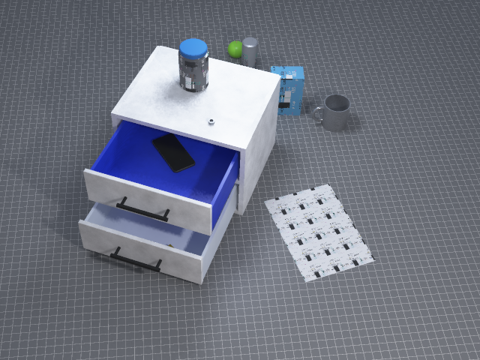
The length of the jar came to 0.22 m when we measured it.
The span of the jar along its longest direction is 0.22 m.
